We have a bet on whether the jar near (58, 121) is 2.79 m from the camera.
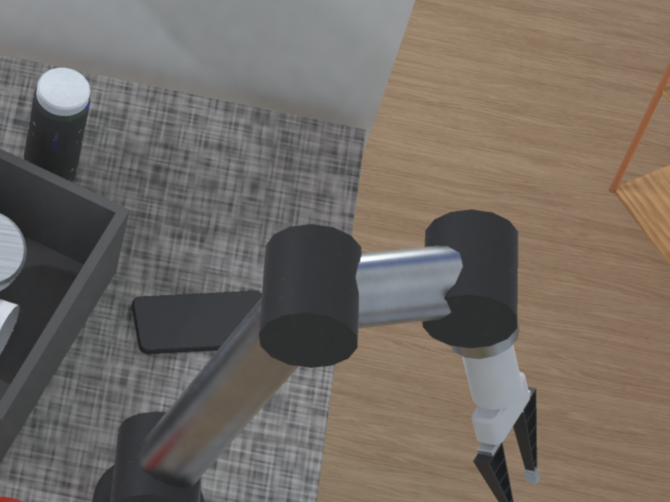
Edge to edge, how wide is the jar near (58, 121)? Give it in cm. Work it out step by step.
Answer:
Distance from the camera ≈ 293.5 cm
Edges: (30, 117), (84, 128)
Apparent span = √((84 - 30)² + (128 - 117)²) = 55 px
Focal length ≈ 2700 px
True span = distance from the camera × apparent span / focal length = 293.5 × 55 / 2700 = 6.0 cm
